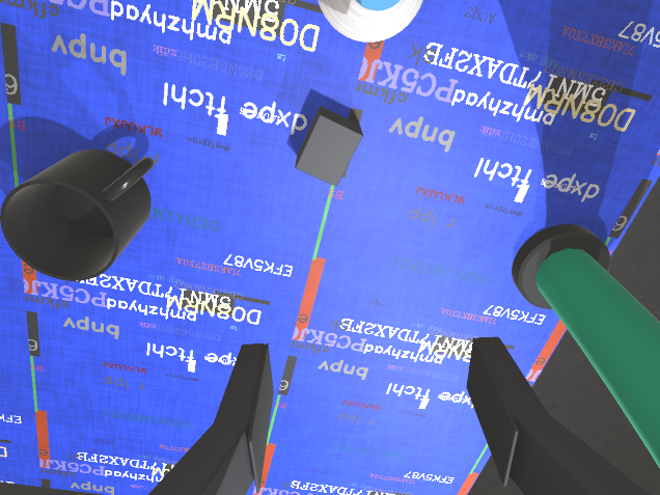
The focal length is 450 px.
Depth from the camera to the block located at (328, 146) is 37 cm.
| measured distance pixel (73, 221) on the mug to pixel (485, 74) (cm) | 39.7 |
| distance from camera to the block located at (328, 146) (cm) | 37 |
